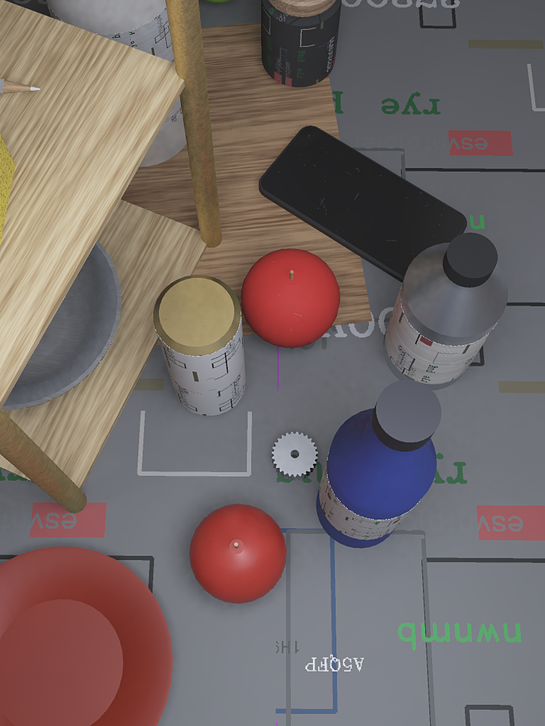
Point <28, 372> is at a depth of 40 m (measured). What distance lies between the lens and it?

That 40 m doesn't fit this picture. I'd estimate 0.636 m.

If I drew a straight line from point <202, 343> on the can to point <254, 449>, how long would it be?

0.14 m

